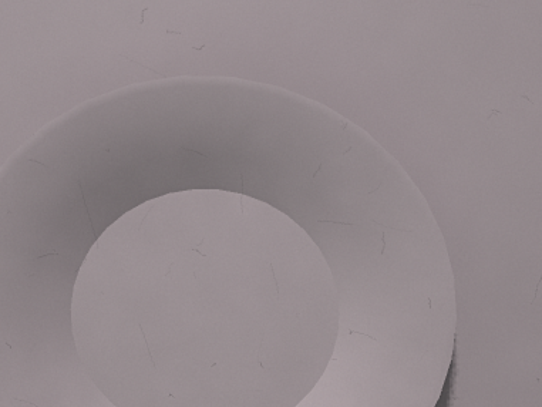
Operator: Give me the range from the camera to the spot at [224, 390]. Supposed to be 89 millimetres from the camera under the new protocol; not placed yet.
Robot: Approximately 225 millimetres.
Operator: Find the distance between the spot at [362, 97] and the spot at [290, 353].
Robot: approx 97 millimetres
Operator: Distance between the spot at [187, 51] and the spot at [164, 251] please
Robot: That's roughly 69 millimetres.
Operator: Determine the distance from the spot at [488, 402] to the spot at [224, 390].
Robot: roughly 106 millimetres
